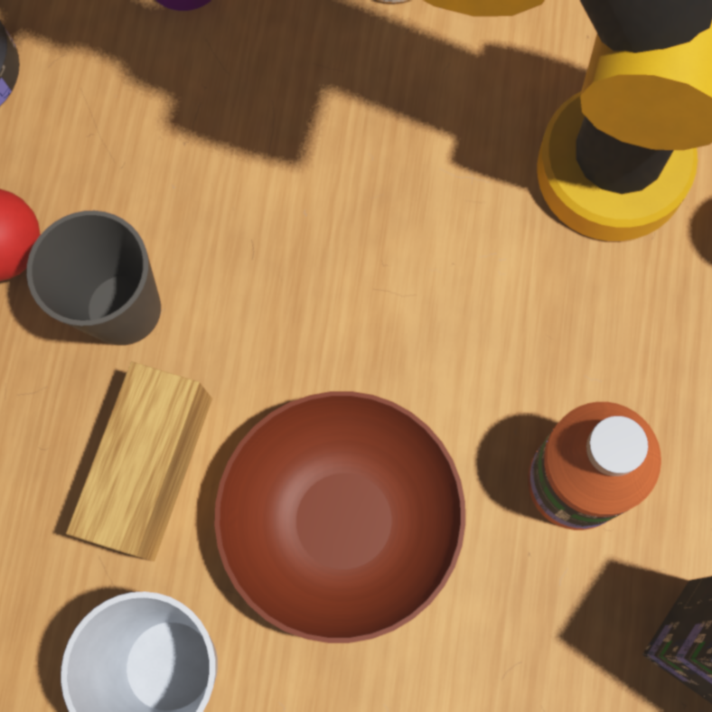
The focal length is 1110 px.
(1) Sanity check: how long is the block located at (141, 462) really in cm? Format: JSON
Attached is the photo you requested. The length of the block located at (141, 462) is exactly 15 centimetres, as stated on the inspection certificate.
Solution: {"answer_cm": 15}
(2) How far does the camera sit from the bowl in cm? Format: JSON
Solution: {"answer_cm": 96}
